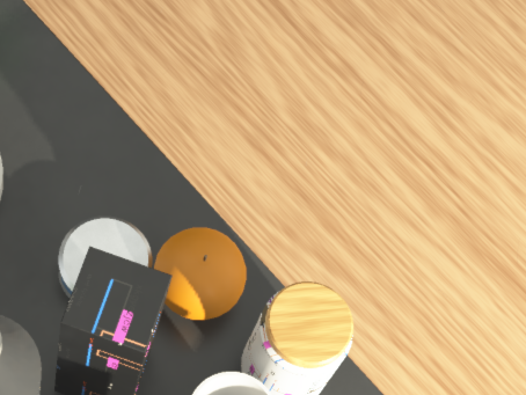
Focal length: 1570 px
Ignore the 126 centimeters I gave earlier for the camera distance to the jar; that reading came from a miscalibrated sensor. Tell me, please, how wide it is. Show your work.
Depth ≈ 129.2 cm
Edges: (260, 316), (335, 370)
Apparent size = √((335 − 260)² + (370 − 316)²) = 92 px
True size = depth × apparent size ÷ focal length = 129.2 × 92 ÷ 1570 = 7.6 cm
